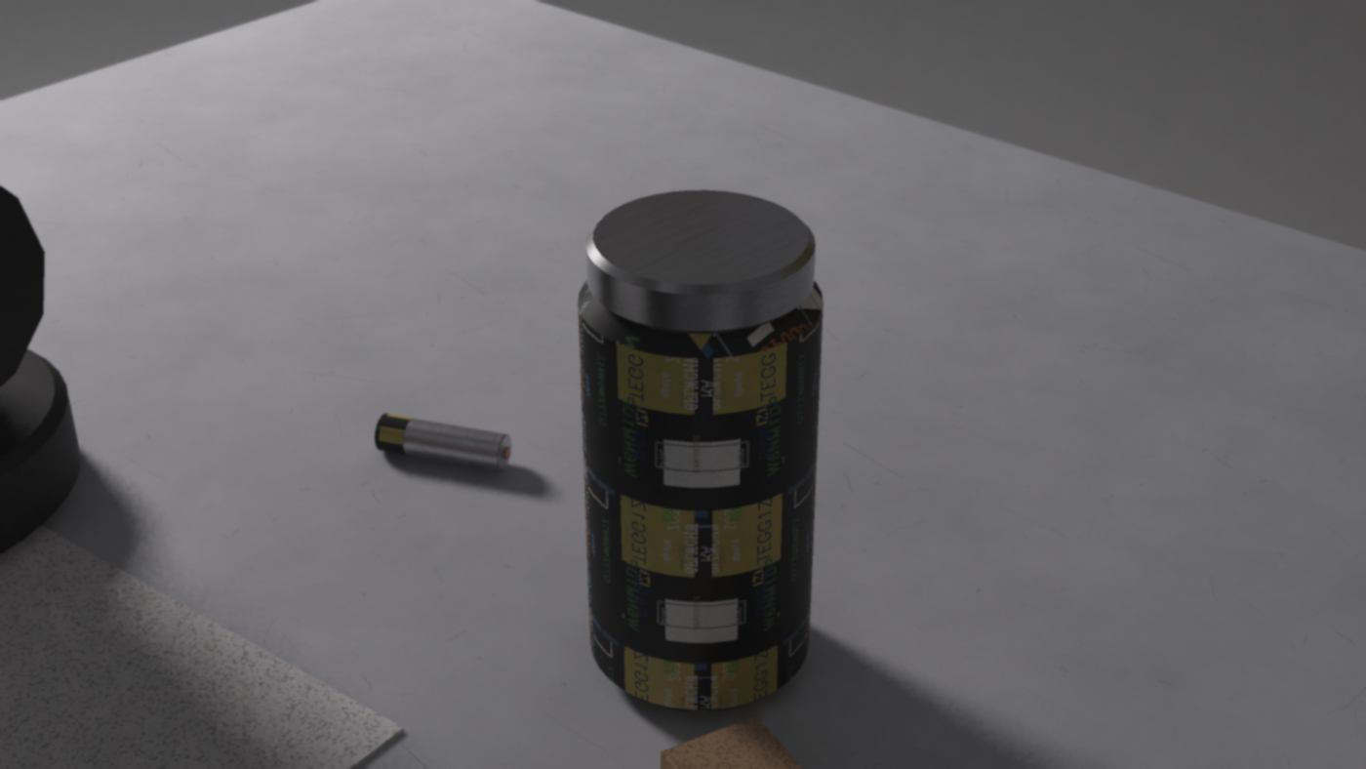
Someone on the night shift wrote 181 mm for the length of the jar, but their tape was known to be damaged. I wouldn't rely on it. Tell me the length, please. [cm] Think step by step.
Depth ≈ 54.0 cm
Endpoints: (700, 190), (700, 710)
Size in pixels = 710 - 190 = 520 px
Focal length ≈ 1820 px
Real size = depth × size in pixels / focal length = 54.0 × 520 / 1820 = 15.4 cm
